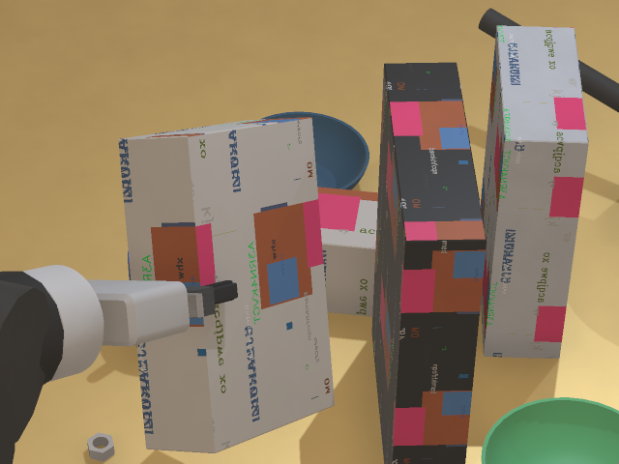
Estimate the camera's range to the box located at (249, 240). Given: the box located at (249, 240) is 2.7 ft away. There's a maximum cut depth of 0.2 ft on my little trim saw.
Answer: 2.7 ft
